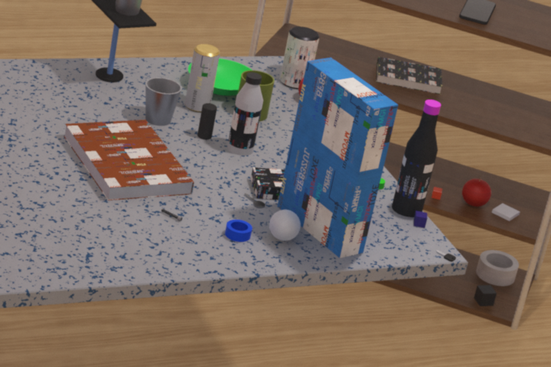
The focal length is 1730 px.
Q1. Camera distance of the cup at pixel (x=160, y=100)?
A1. approximately 3.42 metres

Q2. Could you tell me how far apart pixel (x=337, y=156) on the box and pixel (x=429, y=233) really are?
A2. approximately 0.3 metres

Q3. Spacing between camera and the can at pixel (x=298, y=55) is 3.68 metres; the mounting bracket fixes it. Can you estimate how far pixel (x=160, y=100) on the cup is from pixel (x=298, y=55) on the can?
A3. approximately 0.4 metres

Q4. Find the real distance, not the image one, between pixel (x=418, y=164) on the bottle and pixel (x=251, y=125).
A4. approximately 0.35 metres

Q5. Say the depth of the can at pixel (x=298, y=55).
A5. 3.68 metres

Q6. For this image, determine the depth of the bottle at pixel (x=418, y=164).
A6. approximately 3.25 metres

